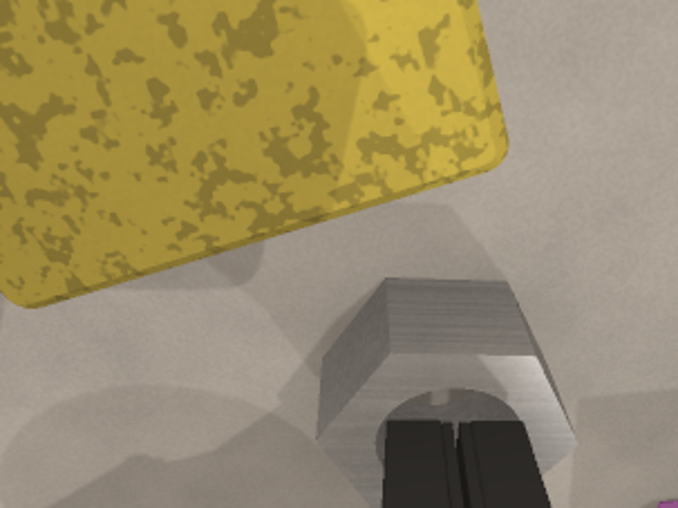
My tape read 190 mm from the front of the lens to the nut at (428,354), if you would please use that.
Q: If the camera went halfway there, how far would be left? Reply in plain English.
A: Going by the figure you gave, it's 95 mm.
